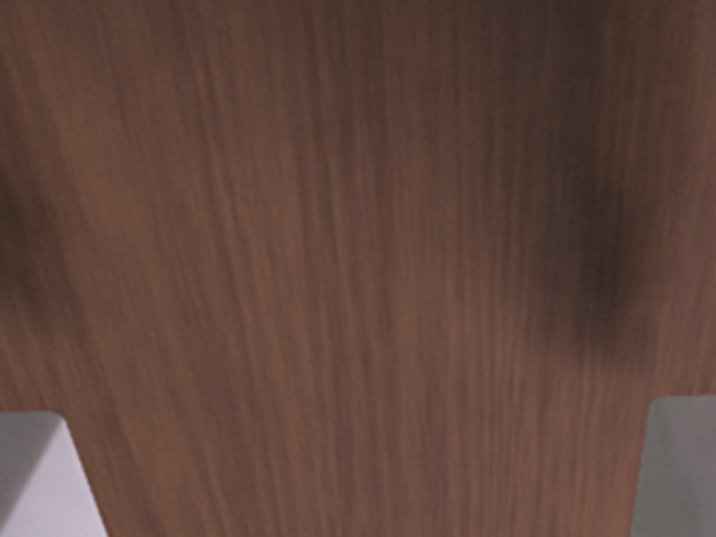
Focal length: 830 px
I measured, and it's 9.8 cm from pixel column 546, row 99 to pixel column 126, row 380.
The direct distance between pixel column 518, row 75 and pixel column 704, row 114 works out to 2.8 cm.
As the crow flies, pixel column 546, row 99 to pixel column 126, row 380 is 9.8 cm.
